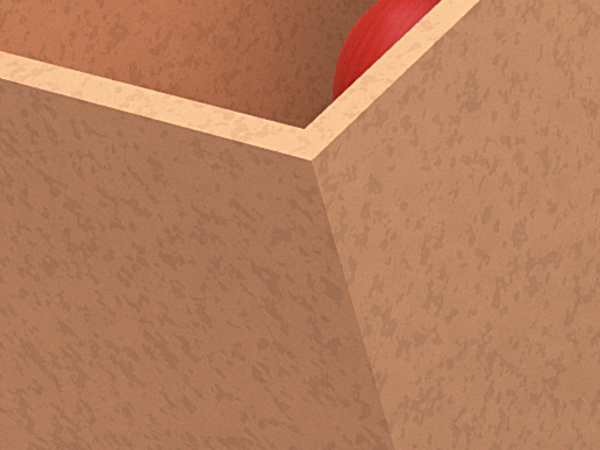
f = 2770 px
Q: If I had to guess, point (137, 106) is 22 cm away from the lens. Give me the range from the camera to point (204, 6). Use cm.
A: 82.7
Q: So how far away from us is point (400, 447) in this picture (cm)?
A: 61.6
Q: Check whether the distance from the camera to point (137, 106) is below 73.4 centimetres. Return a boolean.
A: True
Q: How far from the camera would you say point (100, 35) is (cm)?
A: 79.5
